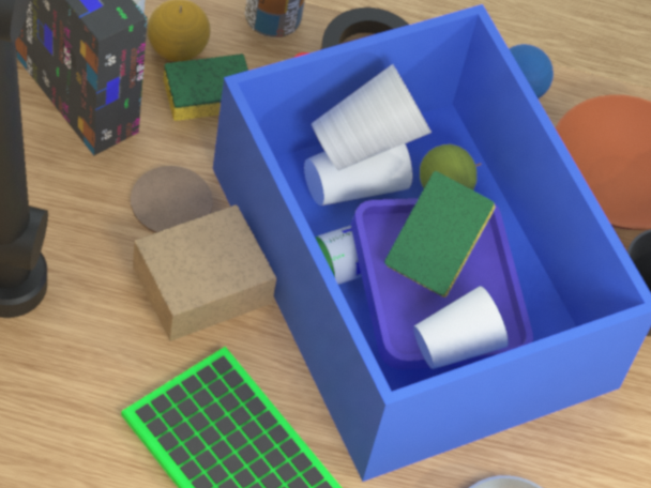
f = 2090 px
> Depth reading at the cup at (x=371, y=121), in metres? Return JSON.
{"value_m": 2.16}
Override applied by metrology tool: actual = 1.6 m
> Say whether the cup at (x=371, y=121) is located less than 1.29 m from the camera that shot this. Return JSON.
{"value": false}
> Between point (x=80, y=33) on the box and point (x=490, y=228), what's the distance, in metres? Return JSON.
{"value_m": 0.35}
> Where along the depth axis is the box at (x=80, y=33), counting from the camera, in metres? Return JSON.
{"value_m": 1.58}
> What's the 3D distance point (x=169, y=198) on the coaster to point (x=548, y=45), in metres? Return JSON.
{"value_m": 0.87}
